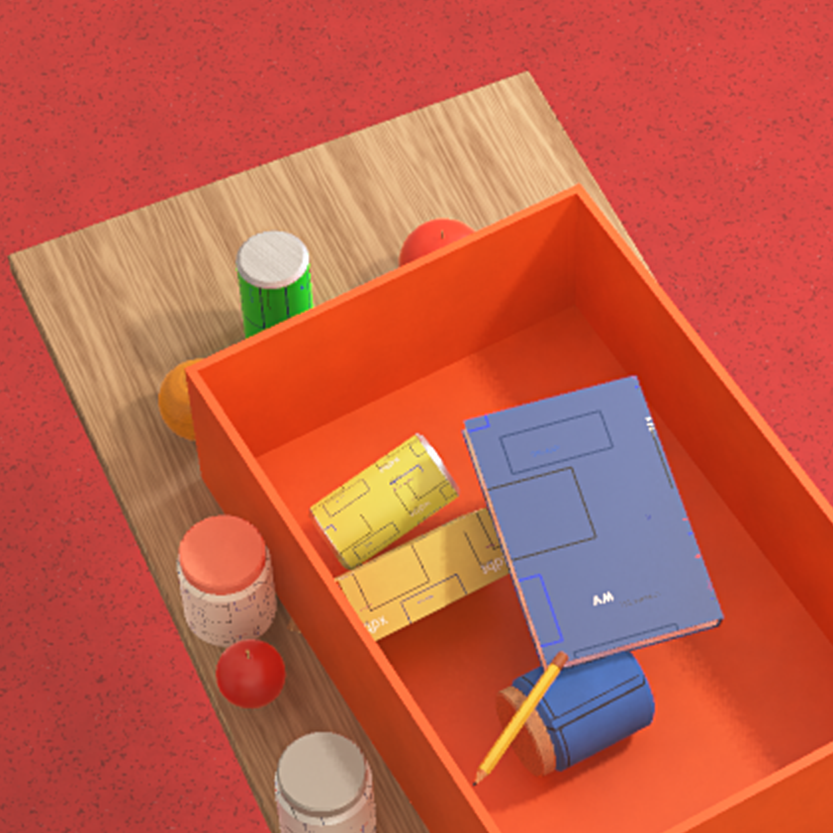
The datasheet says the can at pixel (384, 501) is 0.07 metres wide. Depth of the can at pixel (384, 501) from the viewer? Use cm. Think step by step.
Physical size: about 7.0 cm (from the question)
Endpoints: (362, 471), (405, 533)
Apparent size = sqrt((405 - 362)^2 + (533 - 471)^2) = 75 px
Focal length: about 3220 px
Distance = focal length * physical size / apparent size = 3220 * 7.0 / 75 = 300.5 cm
